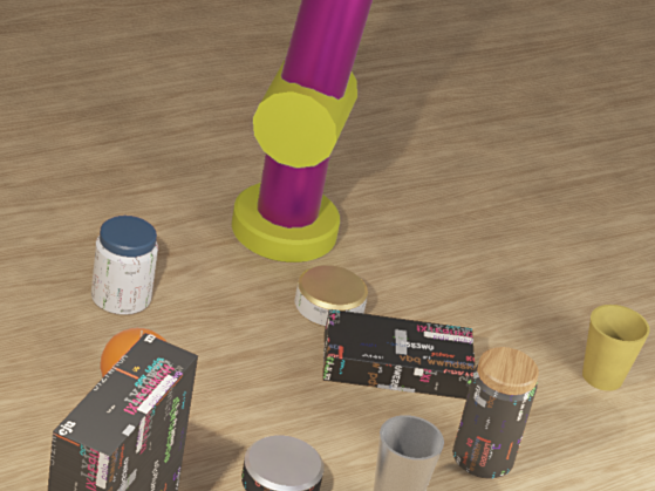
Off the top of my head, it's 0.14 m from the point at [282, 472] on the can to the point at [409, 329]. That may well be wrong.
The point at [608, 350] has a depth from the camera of 2.07 m.
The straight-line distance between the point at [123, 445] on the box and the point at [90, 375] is 0.38 m.
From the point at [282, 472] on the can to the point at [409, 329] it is 0.3 m.
